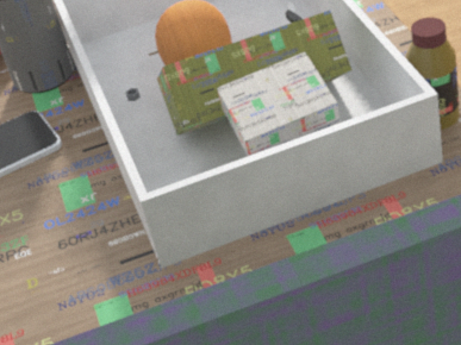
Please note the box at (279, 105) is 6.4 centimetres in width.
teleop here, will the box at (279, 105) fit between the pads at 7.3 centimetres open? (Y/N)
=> Y
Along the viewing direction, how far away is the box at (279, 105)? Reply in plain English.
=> The distance from the camera to the box at (279, 105) is 67.5 centimetres.
